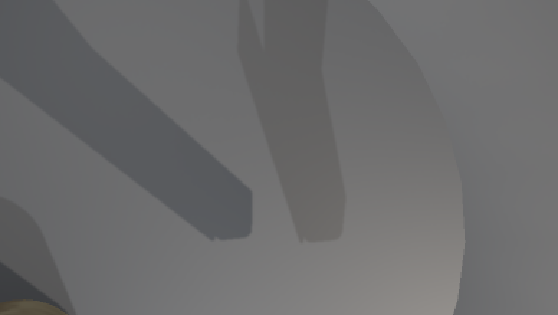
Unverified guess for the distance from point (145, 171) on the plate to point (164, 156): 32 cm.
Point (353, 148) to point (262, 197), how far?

about 1.8 cm

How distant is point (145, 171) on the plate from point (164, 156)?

about 0.4 cm

